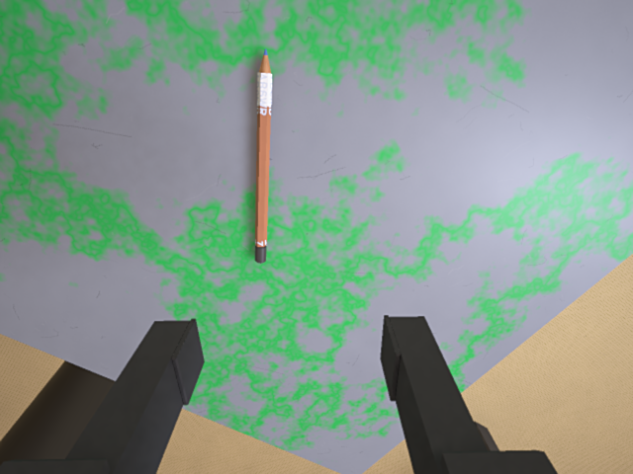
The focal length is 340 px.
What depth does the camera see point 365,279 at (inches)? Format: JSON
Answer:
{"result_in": 10}
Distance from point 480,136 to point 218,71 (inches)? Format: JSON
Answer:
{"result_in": 6.4}
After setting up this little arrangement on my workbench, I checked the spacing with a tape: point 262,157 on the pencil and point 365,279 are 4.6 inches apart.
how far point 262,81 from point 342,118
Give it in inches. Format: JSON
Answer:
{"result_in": 2}
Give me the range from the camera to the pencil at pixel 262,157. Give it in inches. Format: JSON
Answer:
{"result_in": 8}
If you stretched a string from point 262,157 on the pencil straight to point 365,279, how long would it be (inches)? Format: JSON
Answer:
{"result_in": 4.6}
